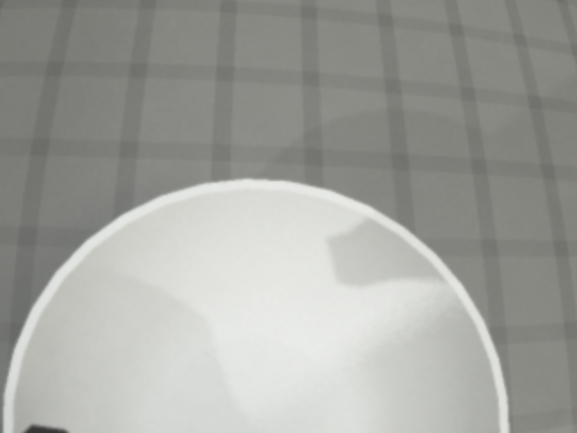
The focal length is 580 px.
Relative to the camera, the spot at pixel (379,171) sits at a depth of 23.5 centimeters.
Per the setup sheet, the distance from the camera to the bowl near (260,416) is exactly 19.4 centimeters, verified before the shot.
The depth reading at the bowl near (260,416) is 19.4 centimeters.
